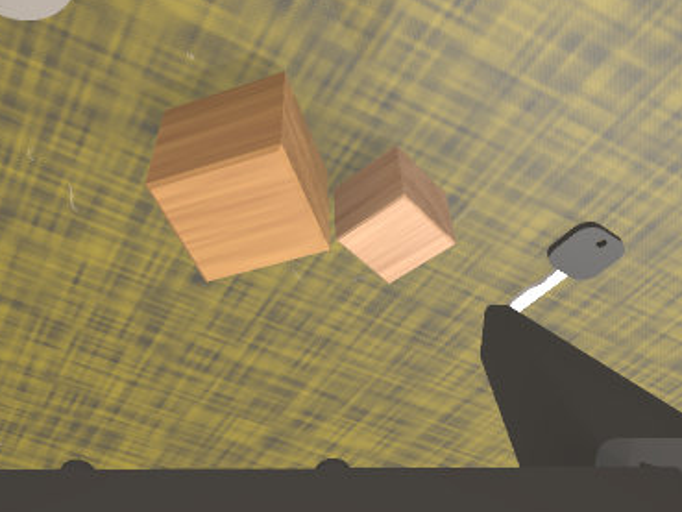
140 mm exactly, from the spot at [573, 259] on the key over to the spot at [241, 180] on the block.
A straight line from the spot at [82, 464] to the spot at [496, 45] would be 180 mm long.
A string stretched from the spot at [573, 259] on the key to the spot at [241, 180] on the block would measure 140 mm.
